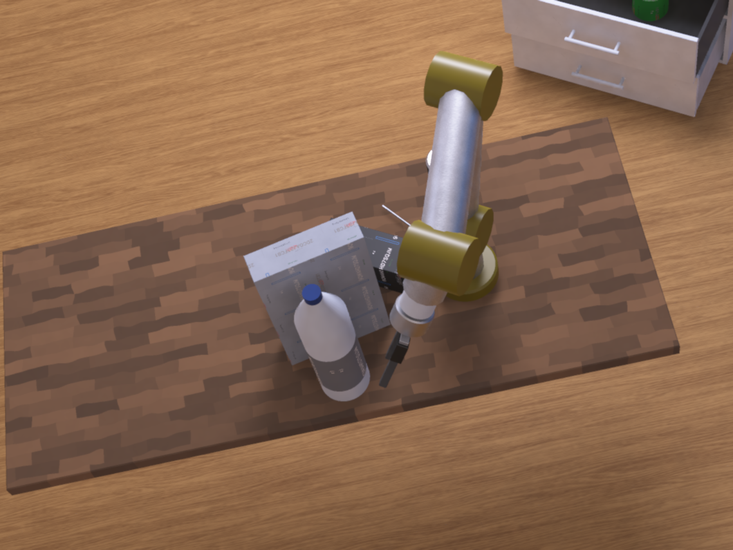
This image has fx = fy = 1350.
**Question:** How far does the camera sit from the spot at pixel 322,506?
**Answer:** Approximately 2.95 m.

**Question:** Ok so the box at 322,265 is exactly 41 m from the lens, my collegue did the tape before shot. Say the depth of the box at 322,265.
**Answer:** Roughly 2.18 m. The 41 m figure must have the wrong number or unit.

